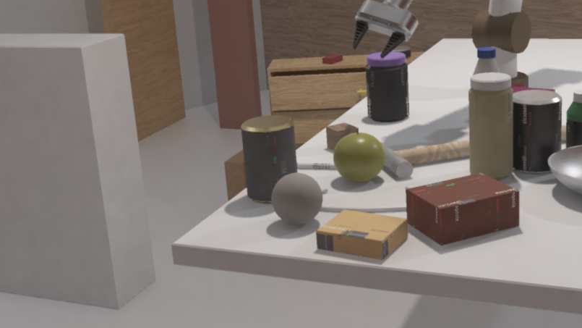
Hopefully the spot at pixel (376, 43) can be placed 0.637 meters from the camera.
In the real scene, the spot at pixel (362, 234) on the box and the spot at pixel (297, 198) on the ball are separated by 0.11 meters, point to point.
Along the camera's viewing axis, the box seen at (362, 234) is 0.981 meters out.
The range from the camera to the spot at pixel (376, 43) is 4.594 meters.
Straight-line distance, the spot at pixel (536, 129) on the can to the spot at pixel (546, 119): 0.021 meters.
